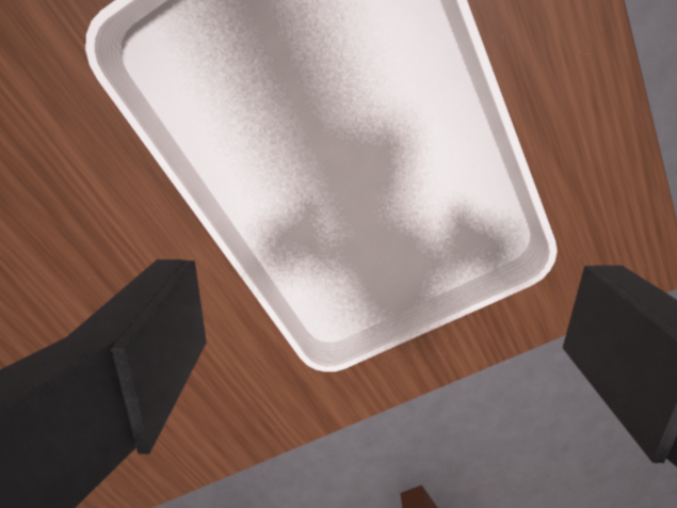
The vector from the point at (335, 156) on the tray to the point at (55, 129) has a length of 18 centimetres.
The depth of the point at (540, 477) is 157 centimetres.
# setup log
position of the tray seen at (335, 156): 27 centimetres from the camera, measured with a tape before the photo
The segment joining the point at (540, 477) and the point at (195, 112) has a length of 183 centimetres.
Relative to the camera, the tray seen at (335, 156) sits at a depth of 27 centimetres.
